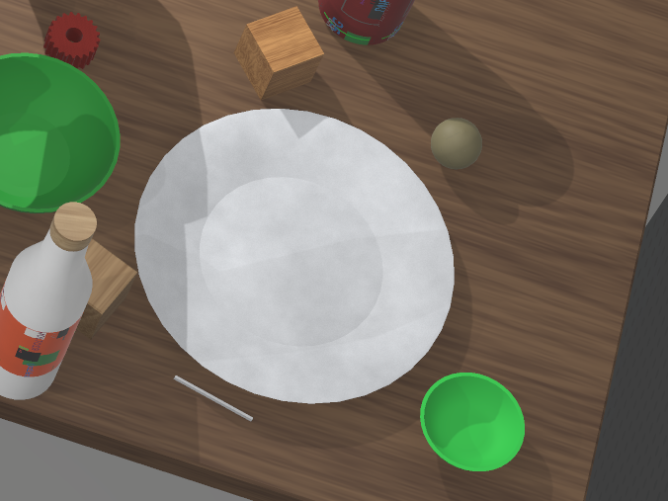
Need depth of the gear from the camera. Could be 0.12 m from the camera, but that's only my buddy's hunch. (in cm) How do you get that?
Actual size ≈ 4.0 cm
Edges: (48, 27), (96, 49)
Apparent size = √((96 - 48)² + (49 - 27)²) = 53 px
Focal length ≈ 4270 px
Distance from the camera = focal length × actual size / apparent size = 4270 × 4.0 / 53 = 322.3 cm
